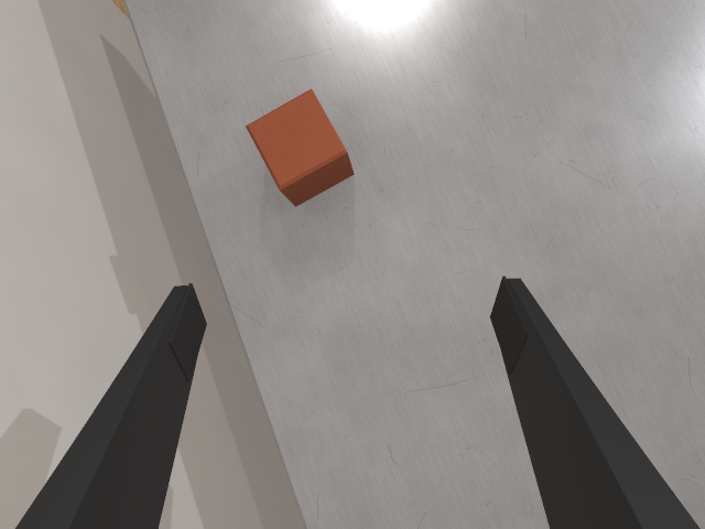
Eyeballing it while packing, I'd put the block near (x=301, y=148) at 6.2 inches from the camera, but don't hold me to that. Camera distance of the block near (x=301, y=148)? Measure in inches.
Around 6.9 inches.
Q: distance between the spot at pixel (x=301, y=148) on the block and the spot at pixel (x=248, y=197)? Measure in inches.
They're about 1.8 inches apart.
